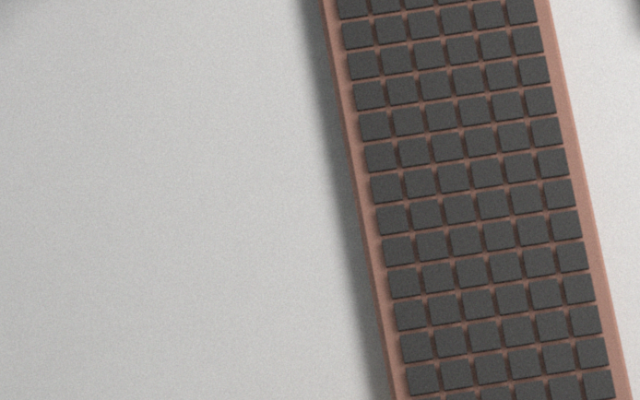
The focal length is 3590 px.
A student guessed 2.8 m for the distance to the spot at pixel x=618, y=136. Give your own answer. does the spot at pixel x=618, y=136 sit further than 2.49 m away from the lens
no
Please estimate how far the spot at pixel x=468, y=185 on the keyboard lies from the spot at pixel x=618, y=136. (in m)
It comes to 0.1 m.
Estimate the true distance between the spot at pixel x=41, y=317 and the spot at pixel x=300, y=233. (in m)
Roughly 0.15 m.
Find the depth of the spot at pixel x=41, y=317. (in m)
Roughly 1.99 m.
